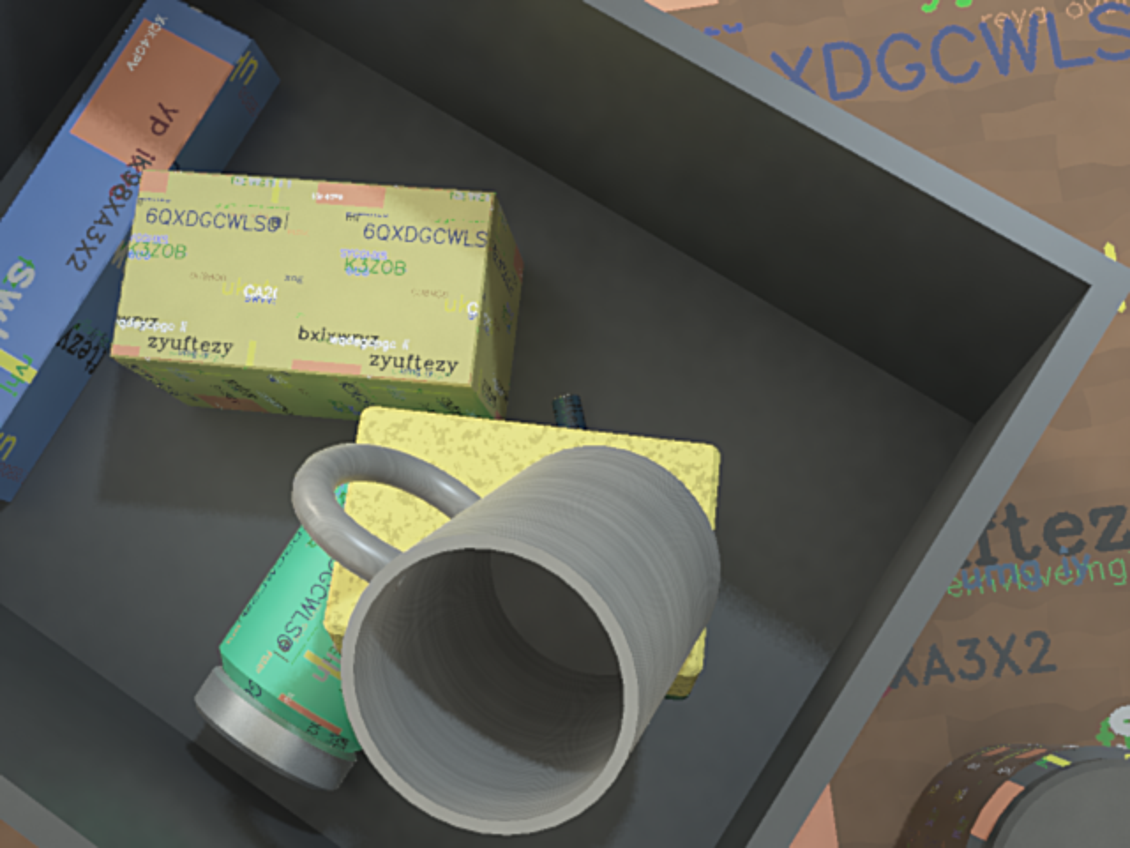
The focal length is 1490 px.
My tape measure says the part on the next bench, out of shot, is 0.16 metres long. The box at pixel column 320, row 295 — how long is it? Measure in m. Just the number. 0.134
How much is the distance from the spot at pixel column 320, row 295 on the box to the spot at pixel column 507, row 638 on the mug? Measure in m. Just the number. 0.138
